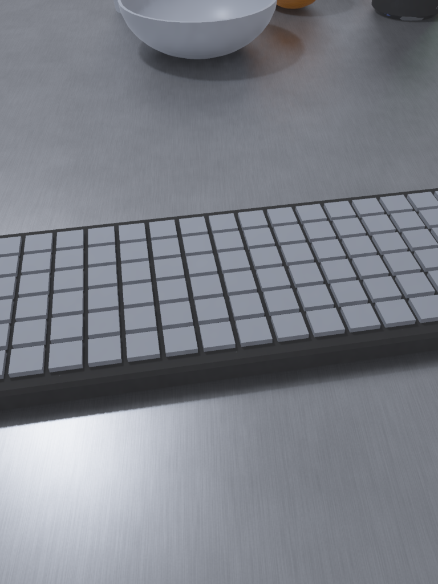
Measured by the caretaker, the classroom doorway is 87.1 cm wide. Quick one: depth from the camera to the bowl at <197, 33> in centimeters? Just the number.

55.1

